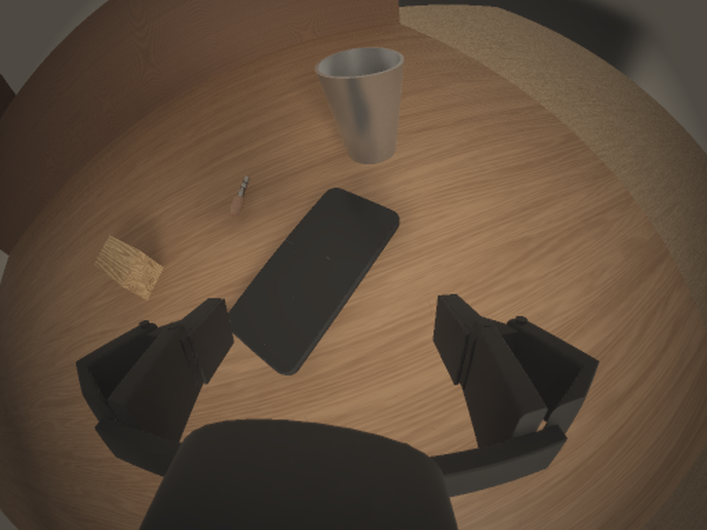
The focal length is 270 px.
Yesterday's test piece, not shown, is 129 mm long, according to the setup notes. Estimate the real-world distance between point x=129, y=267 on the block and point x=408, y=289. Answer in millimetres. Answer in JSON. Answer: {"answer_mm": 250}
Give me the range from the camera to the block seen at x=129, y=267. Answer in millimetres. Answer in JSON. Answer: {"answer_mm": 198}
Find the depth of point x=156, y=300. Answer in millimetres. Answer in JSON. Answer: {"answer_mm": 222}
